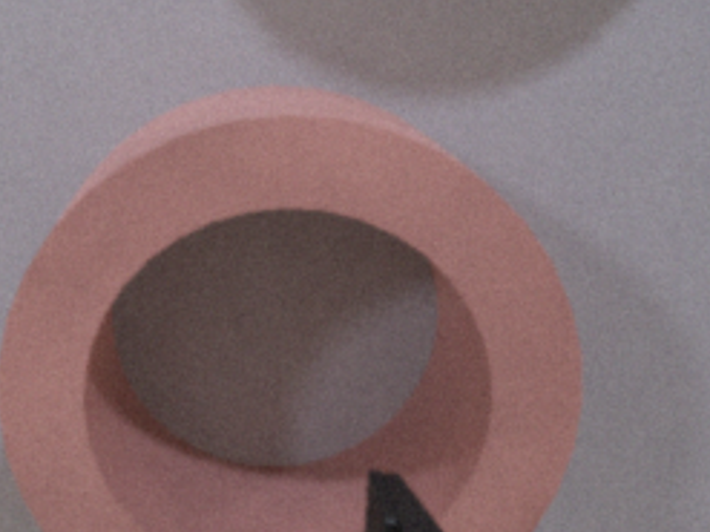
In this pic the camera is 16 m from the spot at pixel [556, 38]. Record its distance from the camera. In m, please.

About 0.218 m, going by the photo. Is 16 m a typo?

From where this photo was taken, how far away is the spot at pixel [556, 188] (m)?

0.228 m

